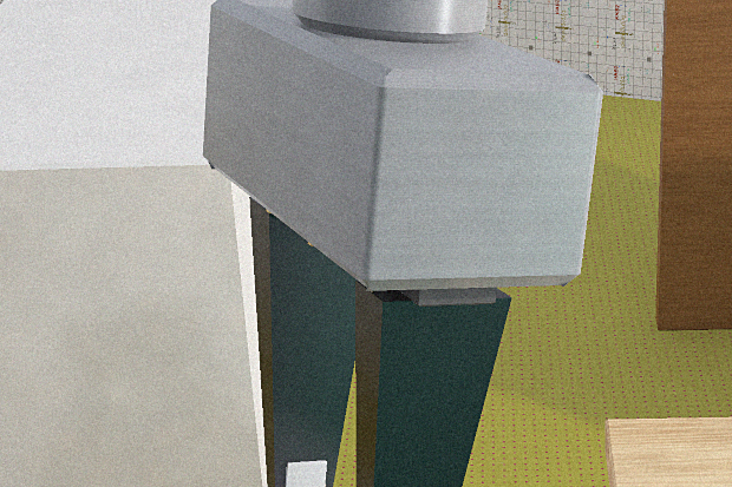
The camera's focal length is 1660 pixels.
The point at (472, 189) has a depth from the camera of 38 centimeters.
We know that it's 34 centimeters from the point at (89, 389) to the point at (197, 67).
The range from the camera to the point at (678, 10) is 267 centimeters.
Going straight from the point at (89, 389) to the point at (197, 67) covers 34 centimeters.
